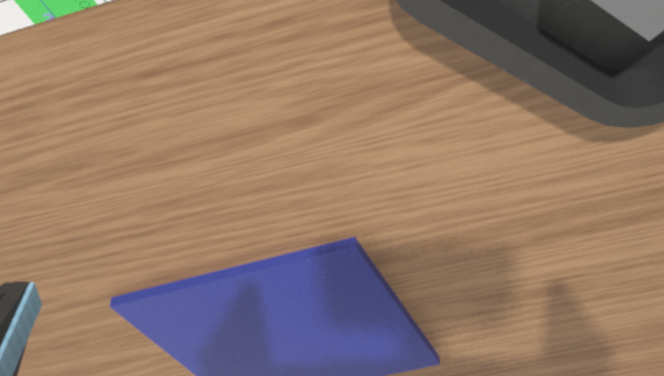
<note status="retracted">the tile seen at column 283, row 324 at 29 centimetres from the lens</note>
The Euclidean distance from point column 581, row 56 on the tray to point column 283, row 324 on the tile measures 17 centimetres.
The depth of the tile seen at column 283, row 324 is 34 centimetres.
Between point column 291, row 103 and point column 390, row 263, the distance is 9 centimetres.
